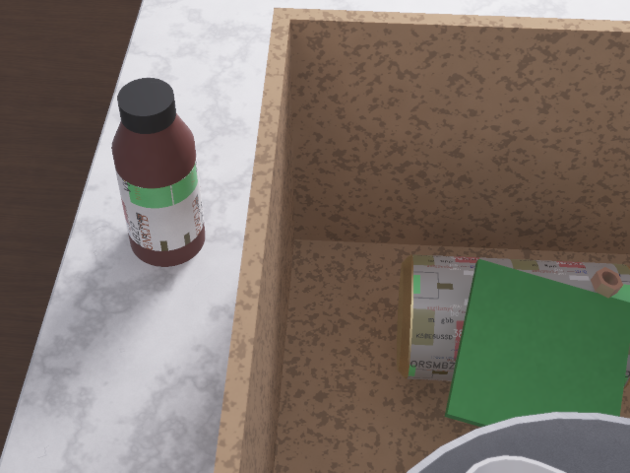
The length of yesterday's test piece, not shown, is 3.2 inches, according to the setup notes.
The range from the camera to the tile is 21 inches.
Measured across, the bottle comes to 2 inches.
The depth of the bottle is 23 inches.
